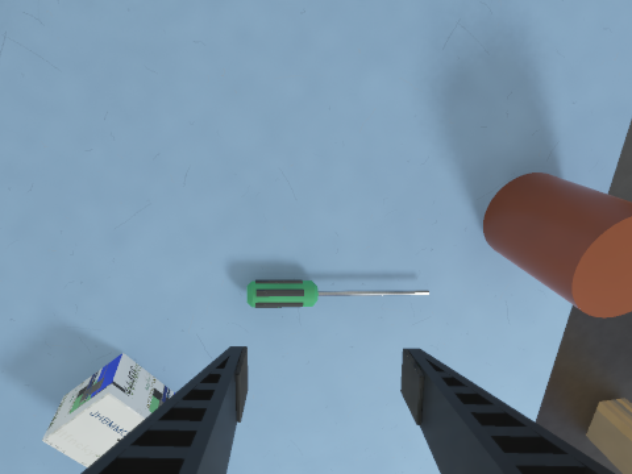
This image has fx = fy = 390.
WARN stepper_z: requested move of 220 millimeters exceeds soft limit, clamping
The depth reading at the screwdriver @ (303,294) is 242 millimeters.
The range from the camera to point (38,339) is 235 millimeters.
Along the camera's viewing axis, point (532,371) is 338 millimeters out.
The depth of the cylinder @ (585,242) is 198 millimeters.
